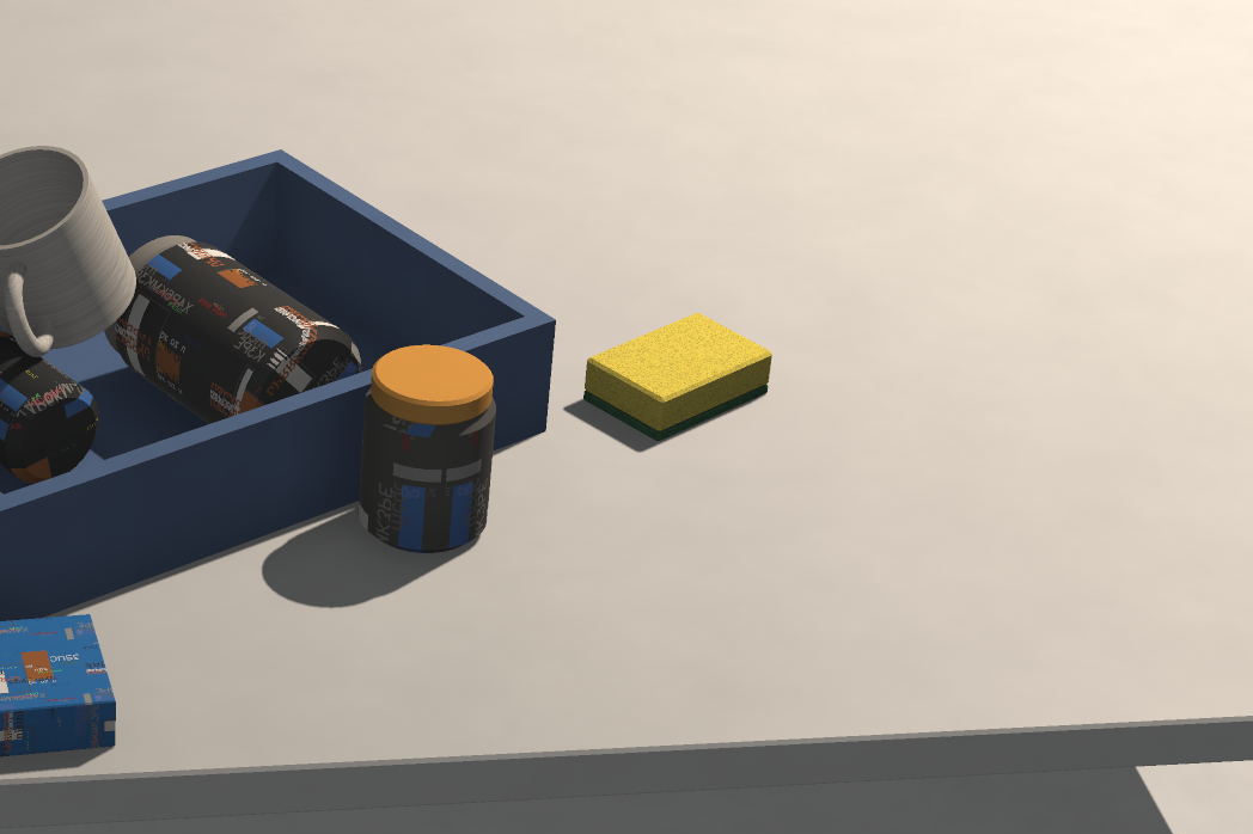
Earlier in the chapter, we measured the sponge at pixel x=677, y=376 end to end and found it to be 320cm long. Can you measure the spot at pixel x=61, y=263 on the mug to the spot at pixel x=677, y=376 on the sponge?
37cm.

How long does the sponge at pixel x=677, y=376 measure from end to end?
I think there's been a mix-up: it looks like 11cm, not 320cm.

